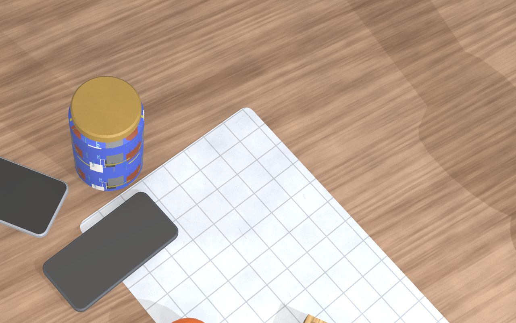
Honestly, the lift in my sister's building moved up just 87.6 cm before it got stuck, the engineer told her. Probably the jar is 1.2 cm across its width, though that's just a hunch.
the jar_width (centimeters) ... 7.7
